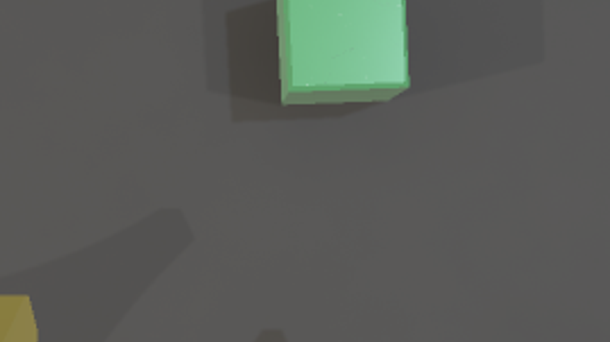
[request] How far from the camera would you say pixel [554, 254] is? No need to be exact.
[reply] It's 26 cm away.
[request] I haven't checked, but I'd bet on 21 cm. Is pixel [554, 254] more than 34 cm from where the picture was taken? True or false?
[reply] false
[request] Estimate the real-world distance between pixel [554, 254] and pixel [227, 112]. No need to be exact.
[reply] 12 cm or so.
